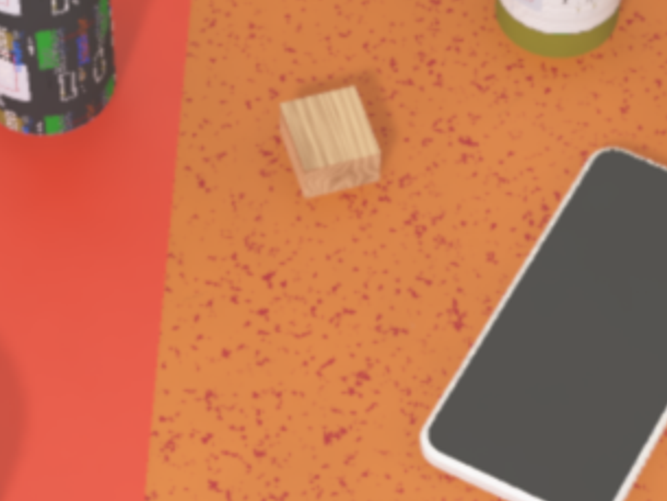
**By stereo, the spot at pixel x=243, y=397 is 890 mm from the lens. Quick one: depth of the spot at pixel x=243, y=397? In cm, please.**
89 cm

